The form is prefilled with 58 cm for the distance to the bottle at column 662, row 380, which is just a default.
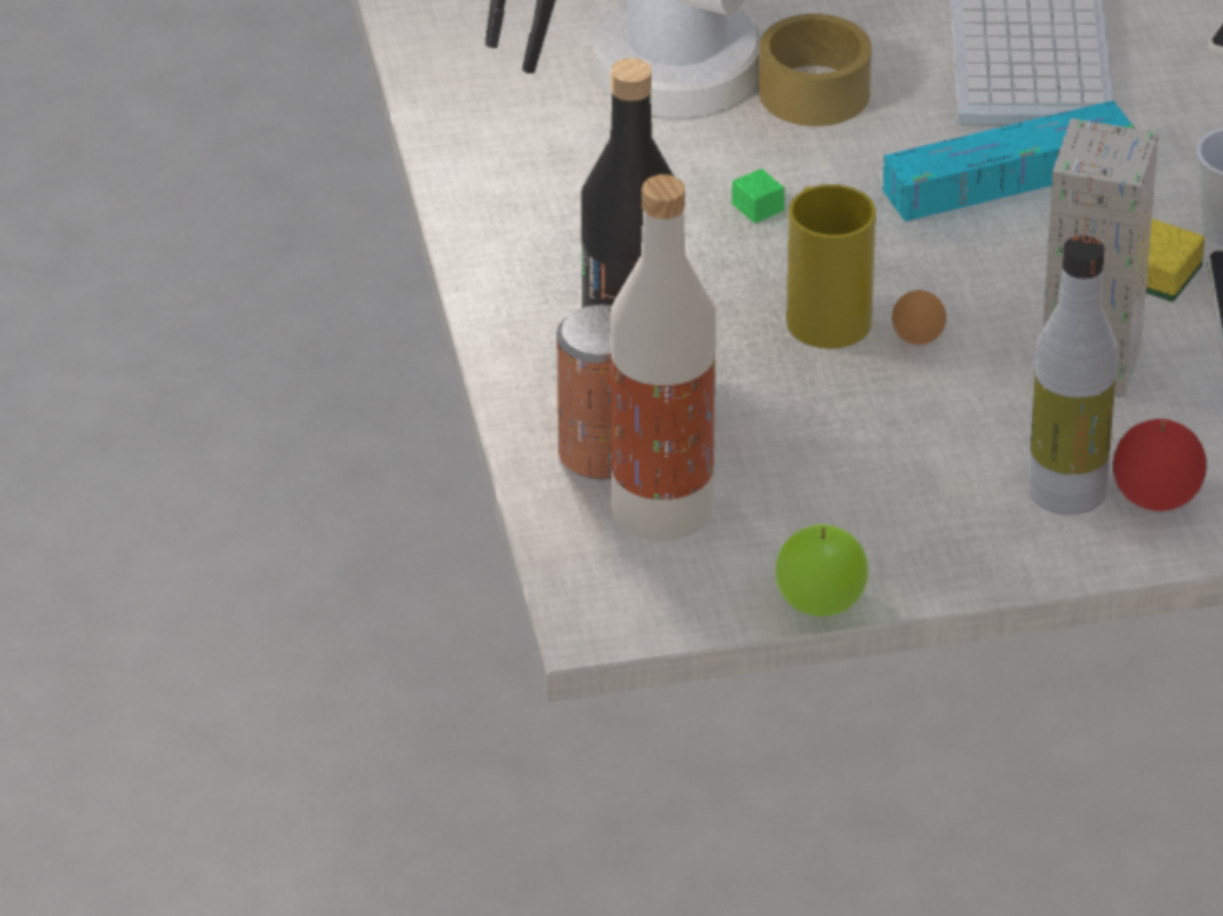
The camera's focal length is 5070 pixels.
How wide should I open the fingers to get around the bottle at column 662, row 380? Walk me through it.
Depth ≈ 367.0 cm
Endpoints: (612, 357), (714, 357)
Span in the image = 714 − 612 = 102 px
Physical span = depth × span in the image ÷ focal length = 367.0 × 102 ÷ 5070 = 7.4 cm
